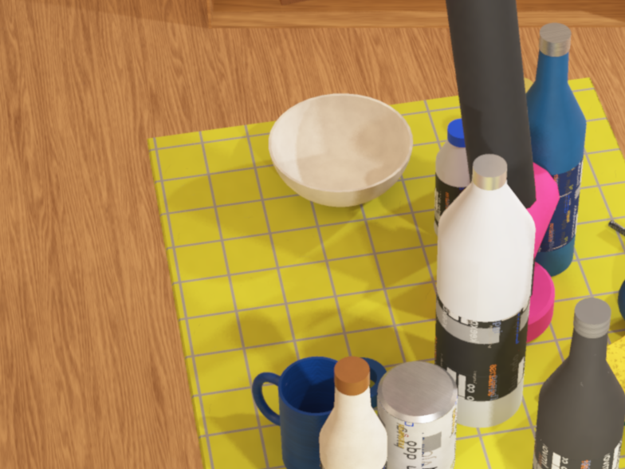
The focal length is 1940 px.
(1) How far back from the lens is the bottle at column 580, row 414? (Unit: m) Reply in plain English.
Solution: Its depth is about 1.64m.
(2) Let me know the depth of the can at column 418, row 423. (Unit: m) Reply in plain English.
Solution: Depth: 1.77m.
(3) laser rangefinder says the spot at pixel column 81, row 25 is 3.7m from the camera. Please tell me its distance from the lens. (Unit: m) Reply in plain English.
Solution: It's 3.7m, as stated.
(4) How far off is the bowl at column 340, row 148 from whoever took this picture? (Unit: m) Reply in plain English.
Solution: The depth is 2.17m.
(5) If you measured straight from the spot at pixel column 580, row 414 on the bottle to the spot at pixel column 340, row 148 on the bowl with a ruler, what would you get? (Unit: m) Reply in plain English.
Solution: Straight line: 0.61m.
